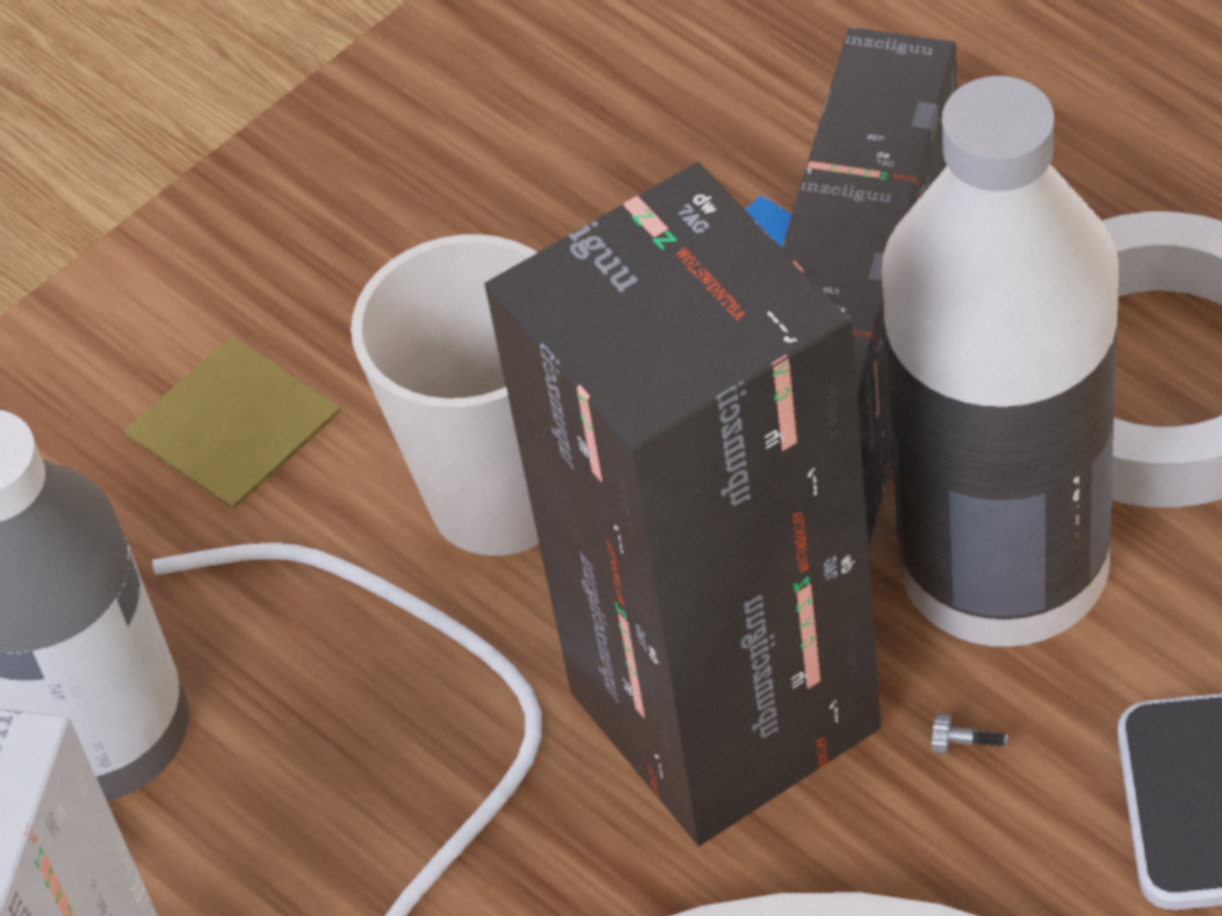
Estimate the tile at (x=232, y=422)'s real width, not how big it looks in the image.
Just about 4.9 centimetres.
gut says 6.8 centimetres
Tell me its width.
The tile at (x=232, y=422): about 4.9 centimetres.
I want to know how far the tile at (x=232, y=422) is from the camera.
I'd estimate 111.4 centimetres.
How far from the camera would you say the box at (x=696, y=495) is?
I'd estimate 88.9 centimetres.
